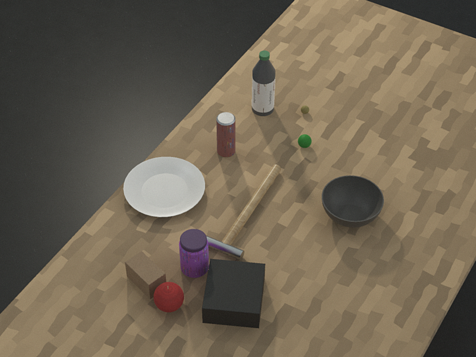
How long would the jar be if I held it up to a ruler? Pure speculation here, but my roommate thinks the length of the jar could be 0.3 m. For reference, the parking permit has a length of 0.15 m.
~0.13 m
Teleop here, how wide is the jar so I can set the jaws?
~0.07 m
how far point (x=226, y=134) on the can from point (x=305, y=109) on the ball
~0.3 m
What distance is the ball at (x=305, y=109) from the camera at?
~2.76 m
